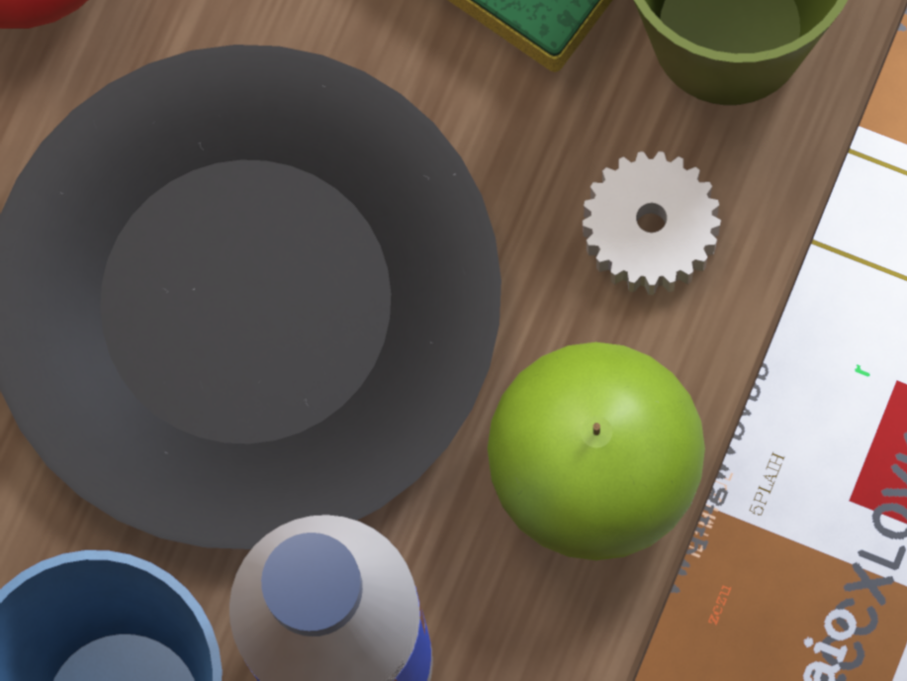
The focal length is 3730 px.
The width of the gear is 0.05 meters.
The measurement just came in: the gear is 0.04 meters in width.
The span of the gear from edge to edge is 0.04 meters.
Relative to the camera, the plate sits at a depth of 1.1 meters.
